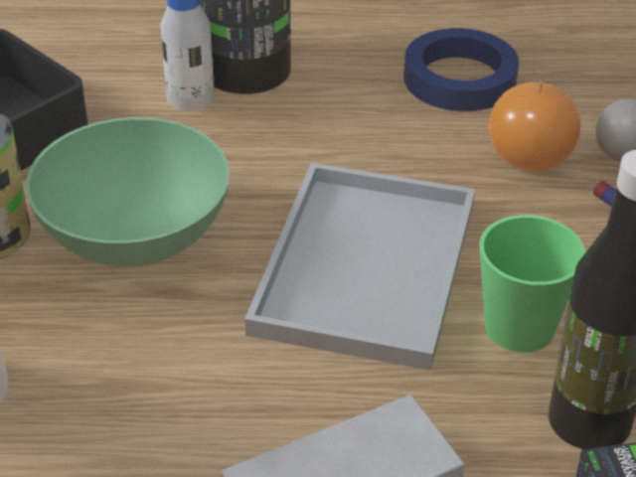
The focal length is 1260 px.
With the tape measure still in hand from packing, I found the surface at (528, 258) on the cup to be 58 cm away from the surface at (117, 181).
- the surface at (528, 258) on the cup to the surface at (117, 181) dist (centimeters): 58
